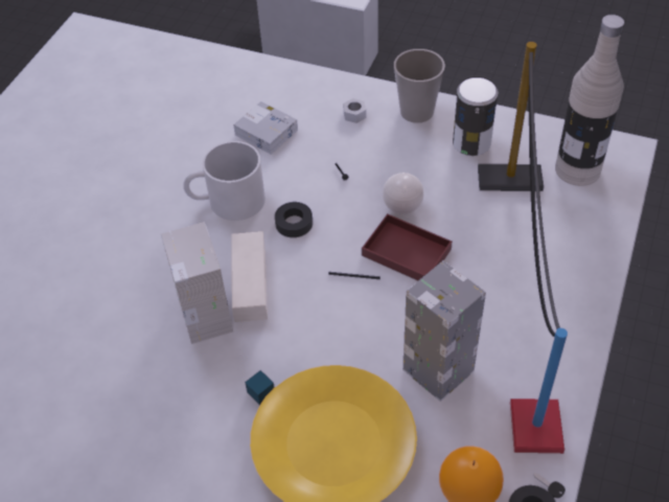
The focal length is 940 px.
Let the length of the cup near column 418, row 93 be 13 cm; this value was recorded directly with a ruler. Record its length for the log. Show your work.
True span ≈ 13.0 cm, as given
So the length is 13.0 cm.
